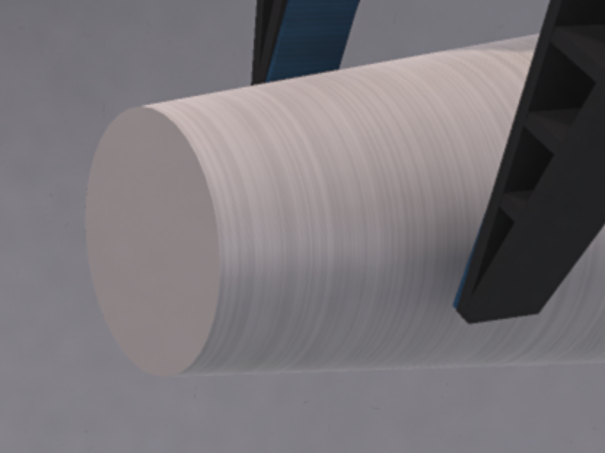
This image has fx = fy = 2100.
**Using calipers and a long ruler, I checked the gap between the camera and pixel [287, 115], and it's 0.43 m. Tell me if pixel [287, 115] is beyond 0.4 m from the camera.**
yes

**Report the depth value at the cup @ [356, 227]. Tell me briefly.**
0.42 m from the camera.

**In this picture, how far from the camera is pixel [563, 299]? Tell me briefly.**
Depth: 0.46 m.

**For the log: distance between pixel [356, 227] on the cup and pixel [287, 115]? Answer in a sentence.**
It comes to 0.03 m.

